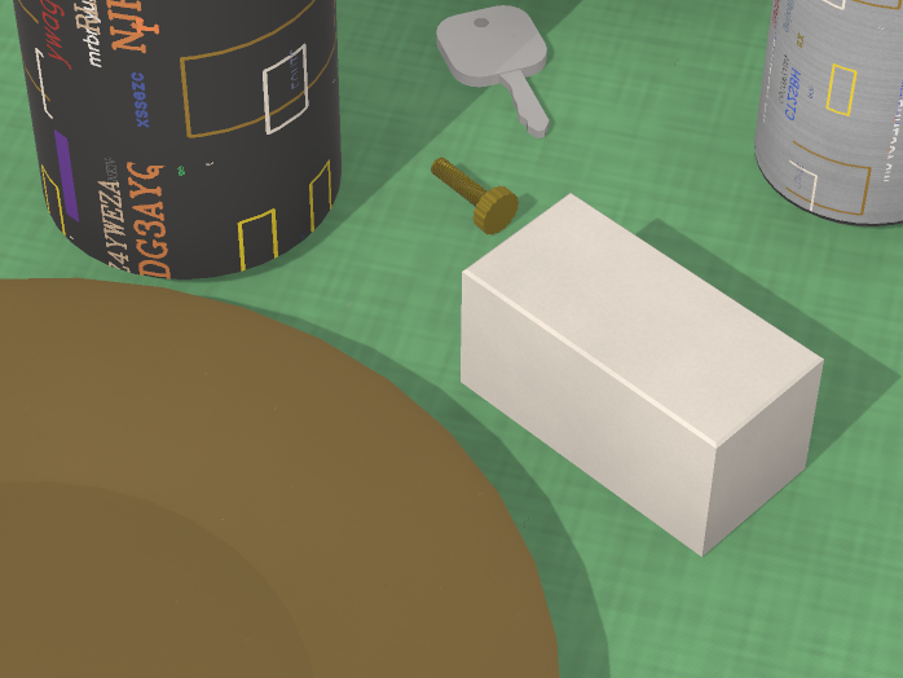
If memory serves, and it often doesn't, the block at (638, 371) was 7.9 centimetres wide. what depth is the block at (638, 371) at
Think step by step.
Real size ≈ 5.1 cm
Edge pixels: (568, 460), (699, 278)
Apparent size = √((699 − 568)² + (460 − 278)²) = 224 px
Focal length ≈ 2500 px
Depth = focal length × real size / apparent size = 2500 × 5.1 / 224 = 56.9 cm
